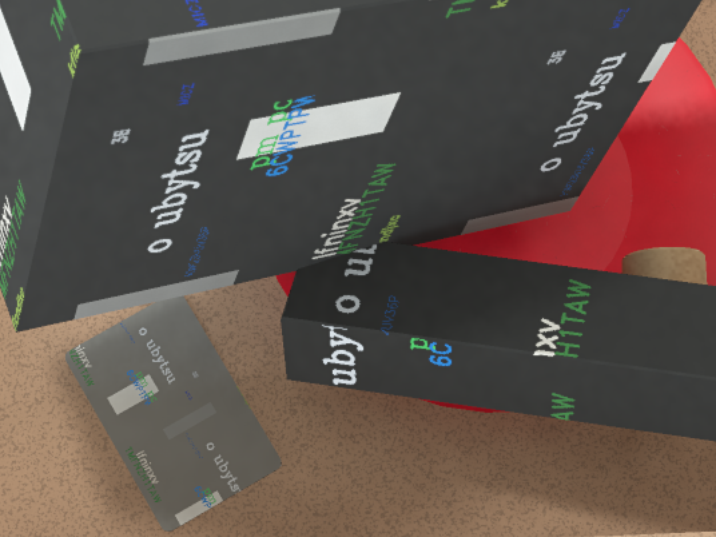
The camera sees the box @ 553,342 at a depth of 73.3 centimetres.
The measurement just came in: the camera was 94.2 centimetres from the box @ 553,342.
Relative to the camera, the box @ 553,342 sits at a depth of 94.2 centimetres.
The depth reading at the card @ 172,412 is 105.6 centimetres.
